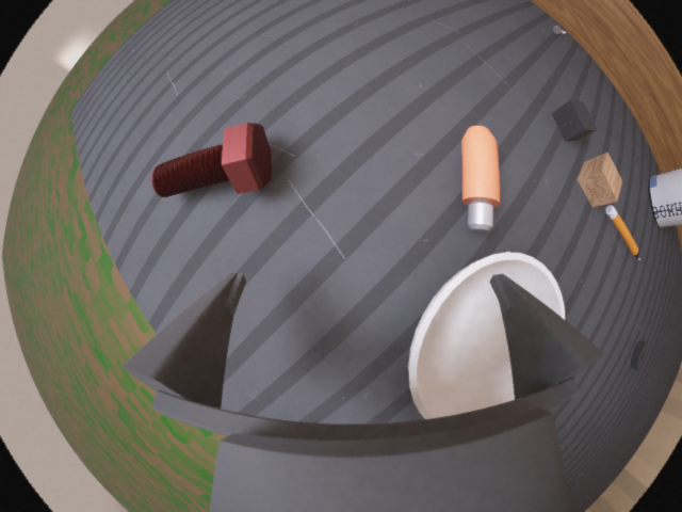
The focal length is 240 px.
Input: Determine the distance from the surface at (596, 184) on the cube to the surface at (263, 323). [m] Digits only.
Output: 0.238
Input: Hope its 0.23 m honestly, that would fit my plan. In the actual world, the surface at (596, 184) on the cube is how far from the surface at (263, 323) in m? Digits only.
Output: 0.238
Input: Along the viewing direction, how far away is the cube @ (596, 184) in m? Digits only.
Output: 0.094
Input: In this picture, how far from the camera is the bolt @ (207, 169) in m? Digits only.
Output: 0.096
